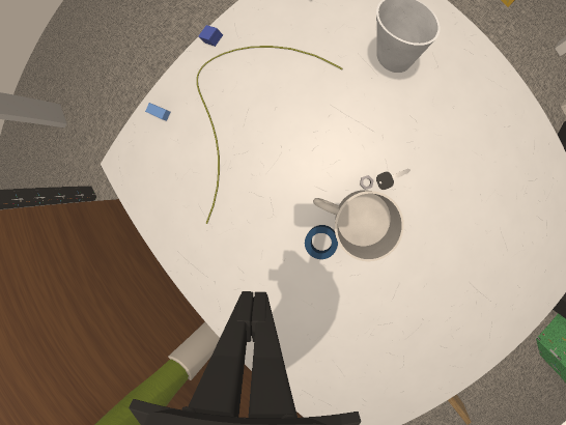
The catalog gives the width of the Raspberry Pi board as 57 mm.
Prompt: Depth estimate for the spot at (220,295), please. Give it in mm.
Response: 443 millimetres from the camera.

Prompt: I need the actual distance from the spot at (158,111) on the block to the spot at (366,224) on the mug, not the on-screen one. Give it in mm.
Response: The distance is about 430 millimetres.

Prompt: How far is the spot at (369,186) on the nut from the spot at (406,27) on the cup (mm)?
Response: It comes to 262 millimetres.

